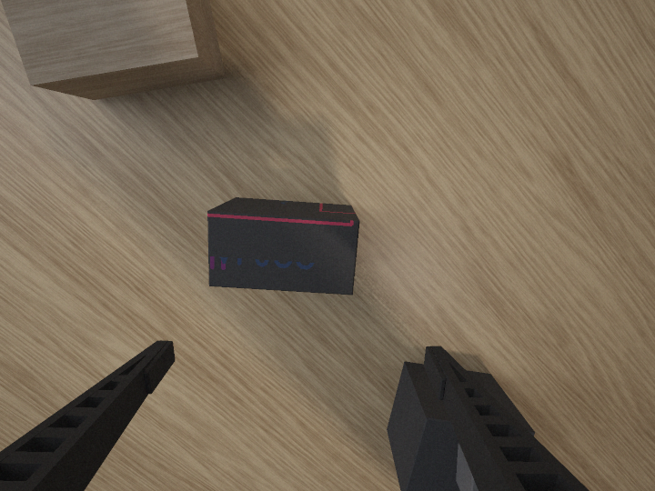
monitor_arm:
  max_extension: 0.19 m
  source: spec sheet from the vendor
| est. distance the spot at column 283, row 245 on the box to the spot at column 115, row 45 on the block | 0.13 m |
